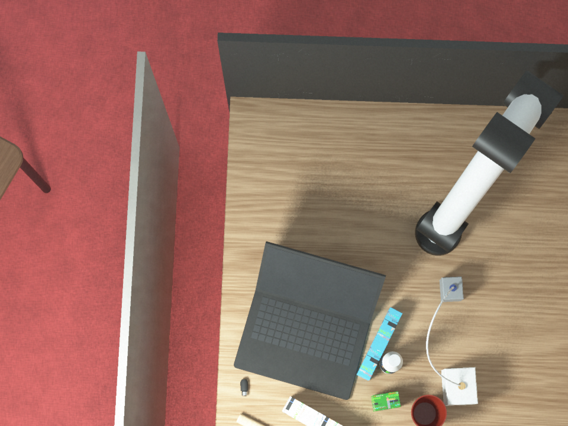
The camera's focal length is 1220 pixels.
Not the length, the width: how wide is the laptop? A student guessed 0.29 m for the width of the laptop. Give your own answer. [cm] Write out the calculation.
Depth ≈ 315.9 cm
Edge pixels: (250, 304), (365, 337)
Size in pixels = √((365 − 250)² + (337 − 304)²) = 120 px
Actual size = depth × size in pixels / focal length = 315.9 × 120 / 1220 = 31.1 cm
